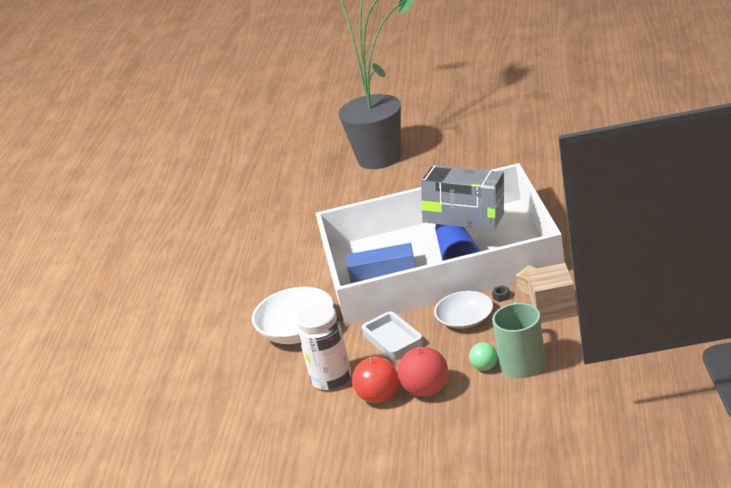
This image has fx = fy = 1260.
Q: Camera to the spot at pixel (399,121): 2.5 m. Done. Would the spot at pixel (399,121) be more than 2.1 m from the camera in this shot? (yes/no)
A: Yes
